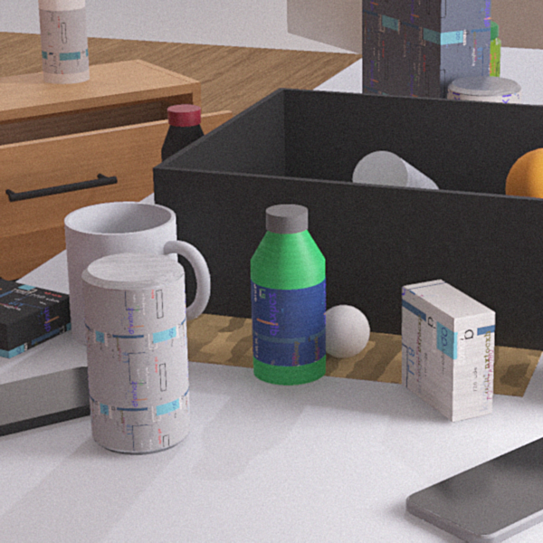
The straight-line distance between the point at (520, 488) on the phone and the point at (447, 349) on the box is 13.3 centimeters.
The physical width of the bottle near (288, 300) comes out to 5.3 centimeters.
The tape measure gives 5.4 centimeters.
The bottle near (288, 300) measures 5.4 centimeters across.
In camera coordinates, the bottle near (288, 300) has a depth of 116 centimeters.
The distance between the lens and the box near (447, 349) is 110.9 centimeters.
